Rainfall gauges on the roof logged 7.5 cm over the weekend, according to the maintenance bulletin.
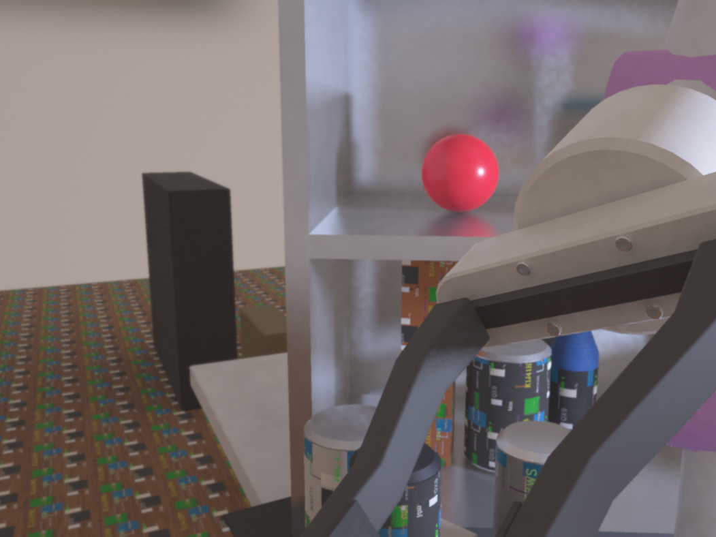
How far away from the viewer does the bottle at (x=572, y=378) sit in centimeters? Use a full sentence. The bottle at (x=572, y=378) sits 64.9 cm from the camera.
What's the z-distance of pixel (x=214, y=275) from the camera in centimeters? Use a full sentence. In camera coordinates, pixel (x=214, y=275) has a depth of 261.4 cm.
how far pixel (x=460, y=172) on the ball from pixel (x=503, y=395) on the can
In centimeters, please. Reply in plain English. Straight-line distance, pixel (x=460, y=172) on the ball to pixel (x=503, y=395) on the can: 19.1 cm.
